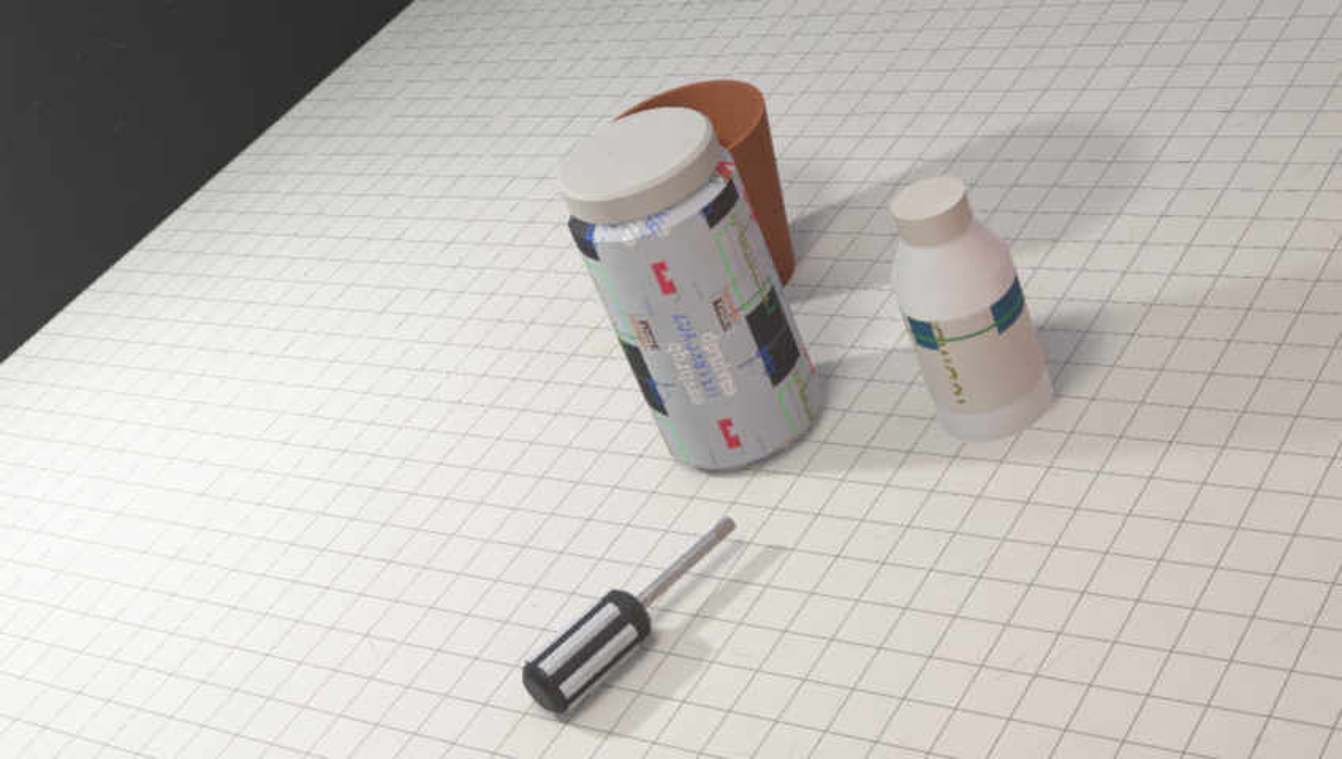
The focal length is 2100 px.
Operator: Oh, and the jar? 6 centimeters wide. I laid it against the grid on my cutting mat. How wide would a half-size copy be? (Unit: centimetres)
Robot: 3 centimeters
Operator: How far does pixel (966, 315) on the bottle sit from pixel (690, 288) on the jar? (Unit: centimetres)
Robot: roughly 9 centimeters
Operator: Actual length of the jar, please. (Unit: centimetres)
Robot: roughly 13 centimeters
